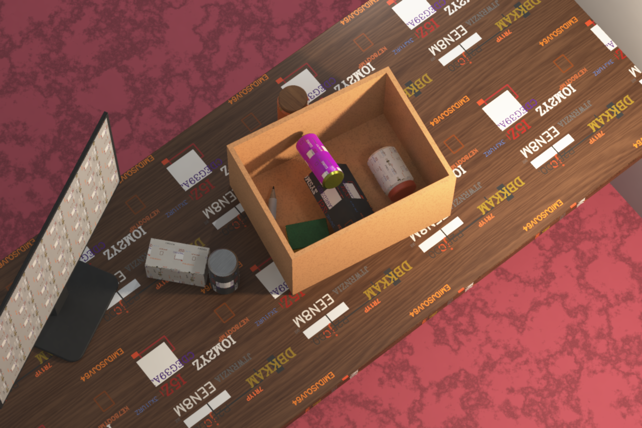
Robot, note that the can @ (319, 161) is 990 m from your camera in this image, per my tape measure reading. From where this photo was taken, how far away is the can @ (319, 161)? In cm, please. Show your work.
990 m can't be right, so I'll go by the picture.
Real size ≈ 13.9 cm
Edge pixels: (302, 136), (337, 185)
Size in pixels = √((337 - 302)² + (185 - 136)²) = 60 px
Focal length ≈ 2210 px
Distance = focal length × real size / size in pixels = 2210 × 13.9 / 60 = 512.0 cm
